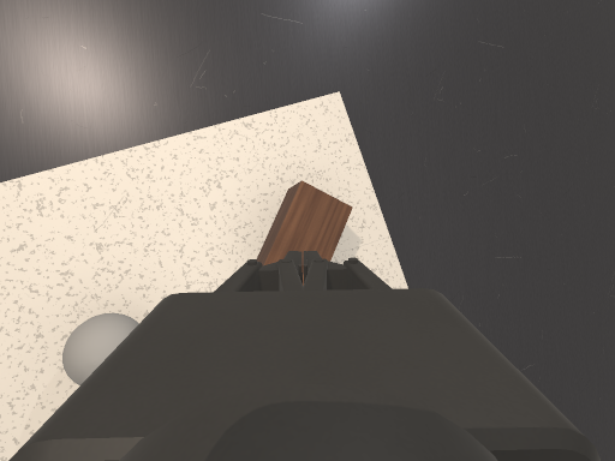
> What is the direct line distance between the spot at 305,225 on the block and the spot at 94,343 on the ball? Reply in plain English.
The segment joining the spot at 305,225 on the block and the spot at 94,343 on the ball has a length of 12.8 cm.
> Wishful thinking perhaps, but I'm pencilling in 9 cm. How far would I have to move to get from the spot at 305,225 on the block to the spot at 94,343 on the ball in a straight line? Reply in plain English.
The 3D distance between the spot at 305,225 on the block and the spot at 94,343 on the ball comes to 12.8 cm.
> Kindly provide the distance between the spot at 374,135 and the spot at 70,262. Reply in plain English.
The straight-line distance between the spot at 374,135 and the spot at 70,262 is 22.8 cm.
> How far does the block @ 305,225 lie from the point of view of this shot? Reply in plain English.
The z-distance from the camera to the block @ 305,225 is 20.1 cm.
